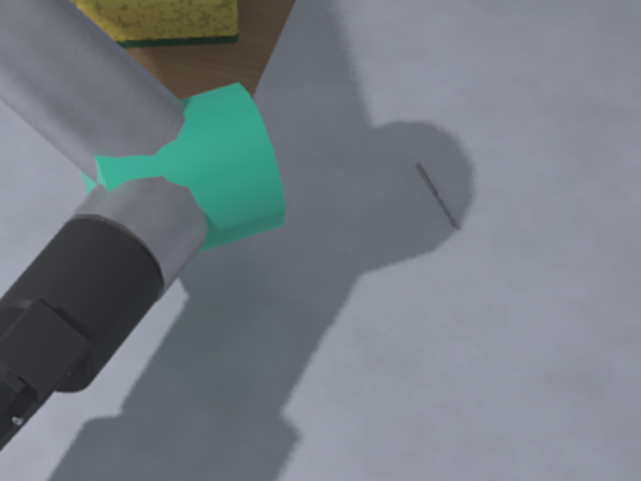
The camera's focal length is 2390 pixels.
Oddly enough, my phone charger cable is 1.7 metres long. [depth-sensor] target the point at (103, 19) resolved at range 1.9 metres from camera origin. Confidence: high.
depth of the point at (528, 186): 1.834 metres
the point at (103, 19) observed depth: 1.9 metres
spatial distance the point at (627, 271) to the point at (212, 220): 0.338 metres
